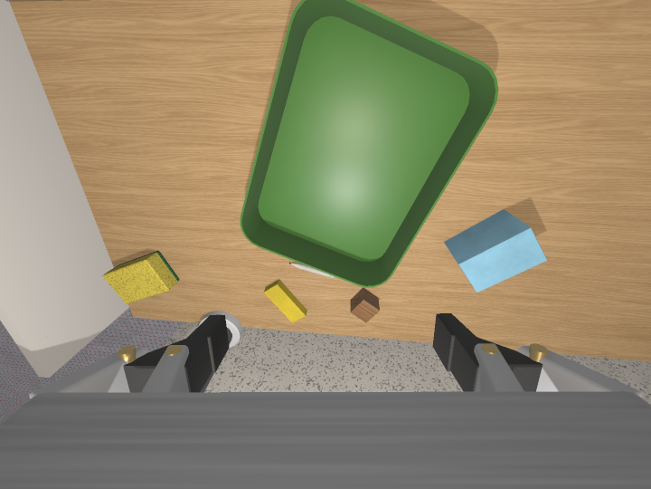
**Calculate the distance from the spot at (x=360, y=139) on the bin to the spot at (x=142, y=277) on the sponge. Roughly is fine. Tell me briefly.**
About 45 cm, straight-line.

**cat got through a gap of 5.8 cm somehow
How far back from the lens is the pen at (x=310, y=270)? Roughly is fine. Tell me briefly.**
The pen at (x=310, y=270) sits about 49 cm away.

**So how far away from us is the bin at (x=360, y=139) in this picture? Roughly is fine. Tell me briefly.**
Approximately 39 cm.

